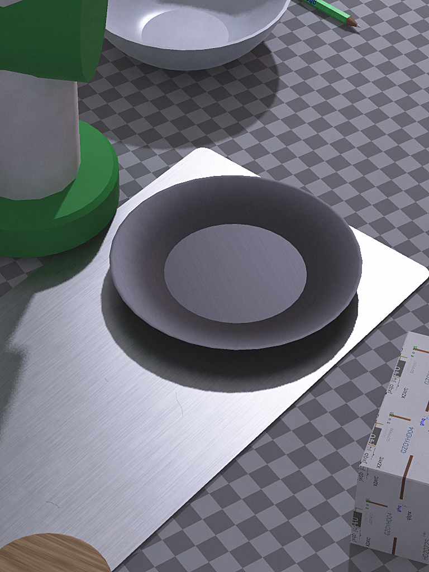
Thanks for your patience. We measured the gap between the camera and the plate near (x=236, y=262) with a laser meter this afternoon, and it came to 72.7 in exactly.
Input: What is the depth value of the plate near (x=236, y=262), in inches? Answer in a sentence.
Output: Relative to the camera, the plate near (x=236, y=262) sits at a depth of 72.7 in.
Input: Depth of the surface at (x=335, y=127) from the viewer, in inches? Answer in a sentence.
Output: The z-distance from the camera to the surface at (x=335, y=127) is 79.6 in.
